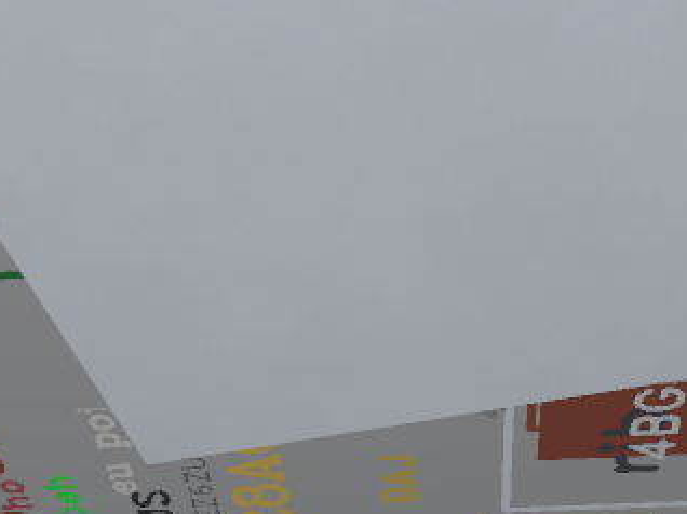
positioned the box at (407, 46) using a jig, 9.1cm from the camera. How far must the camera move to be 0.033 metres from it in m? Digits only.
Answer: 0.058
